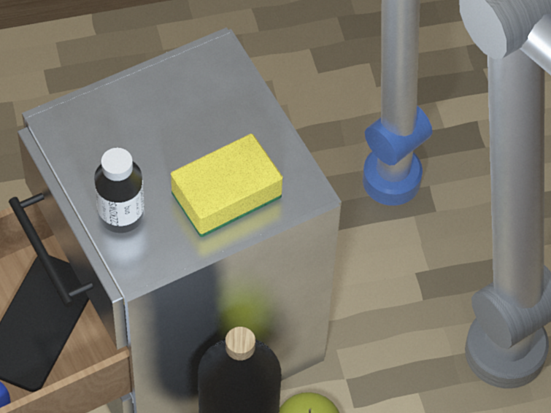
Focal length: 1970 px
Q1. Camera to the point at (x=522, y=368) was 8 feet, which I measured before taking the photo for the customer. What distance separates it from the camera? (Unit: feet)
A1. 8 feet

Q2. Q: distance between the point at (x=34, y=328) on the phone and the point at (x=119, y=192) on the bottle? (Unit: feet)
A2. Approx. 1 foot

